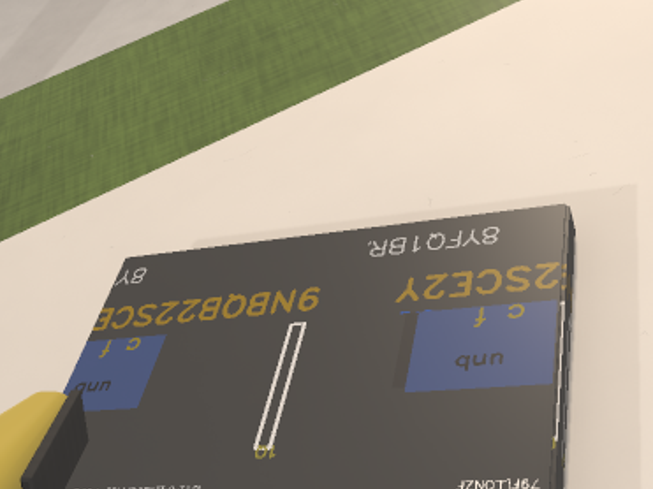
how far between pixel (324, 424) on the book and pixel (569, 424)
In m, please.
0.059 m
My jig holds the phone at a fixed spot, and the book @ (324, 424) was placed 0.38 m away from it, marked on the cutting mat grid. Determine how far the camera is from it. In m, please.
0.38 m
